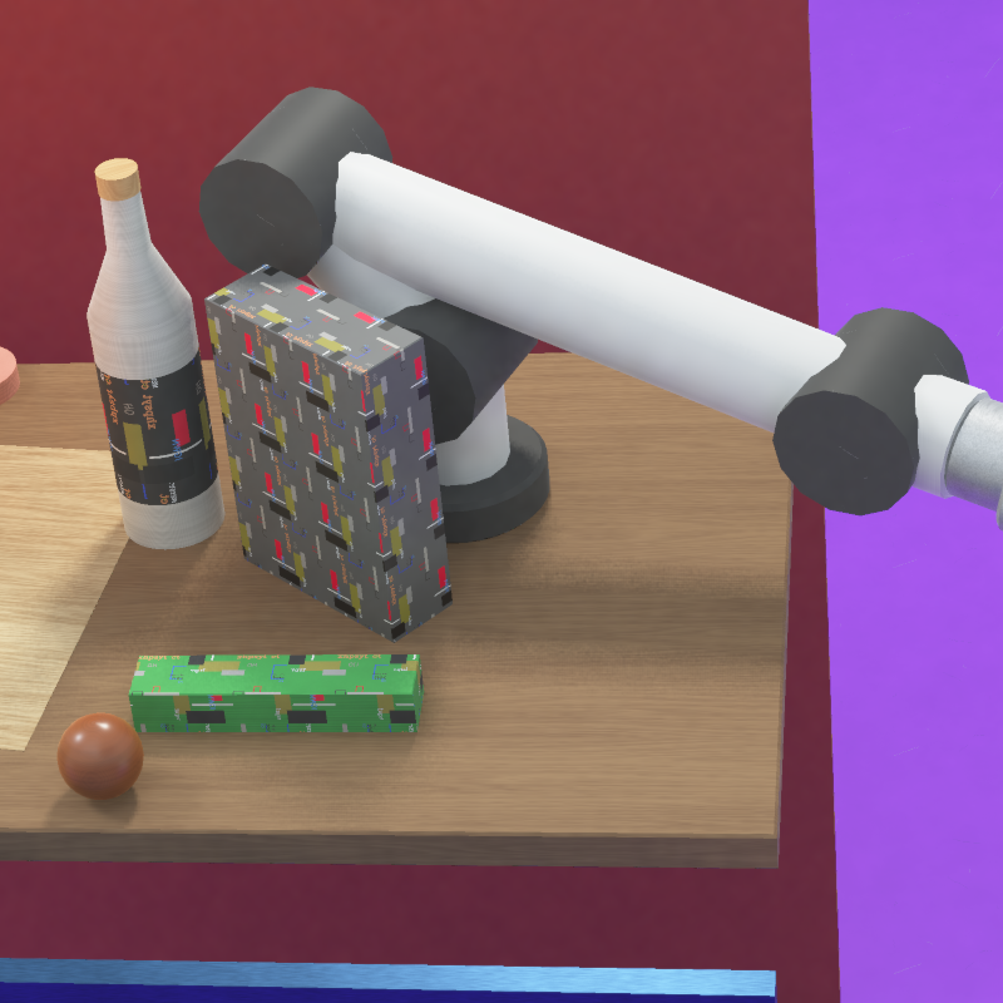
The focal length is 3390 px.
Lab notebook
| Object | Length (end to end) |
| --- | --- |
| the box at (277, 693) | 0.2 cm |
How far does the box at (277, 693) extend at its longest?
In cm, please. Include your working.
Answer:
0.2 cm can't be right, so I'll go by the picture.
Distance ≈ 229.2 cm
Opposite edges: (129, 693), (423, 693)
Apparent size = 423 - 129 = 294 px
Physical size = distance · apparent size / focal length = 229.2 · 294 / 3390 = 19.9 cm
